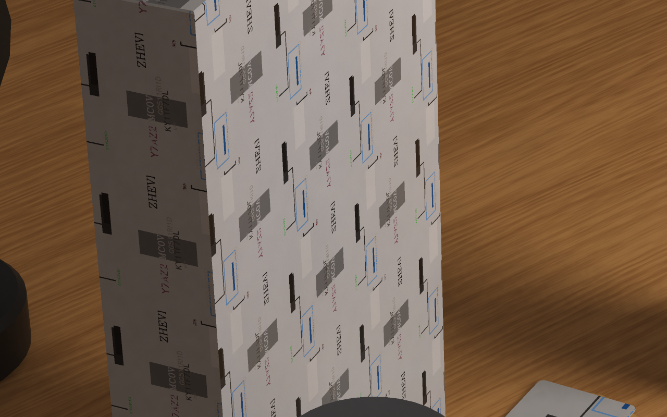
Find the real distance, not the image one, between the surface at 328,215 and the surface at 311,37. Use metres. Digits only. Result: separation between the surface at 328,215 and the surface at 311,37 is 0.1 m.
0.1
